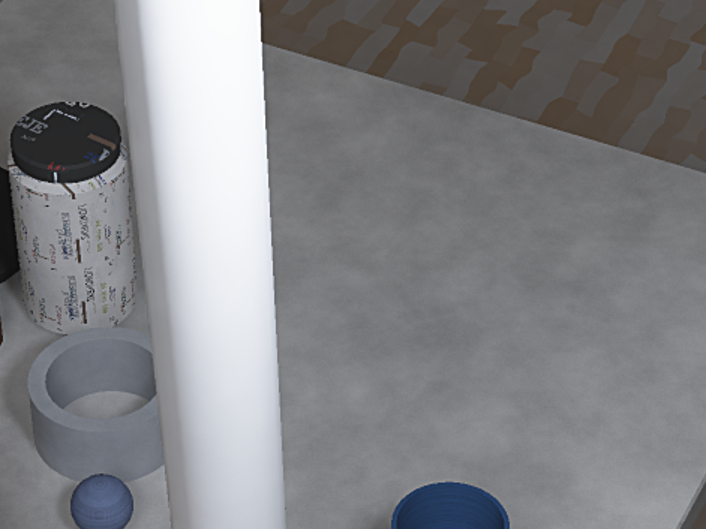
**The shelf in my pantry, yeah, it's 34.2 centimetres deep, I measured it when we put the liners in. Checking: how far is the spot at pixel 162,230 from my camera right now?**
I'd say 103.6 centimetres.

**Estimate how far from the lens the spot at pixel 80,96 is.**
I'd say 193.8 centimetres.

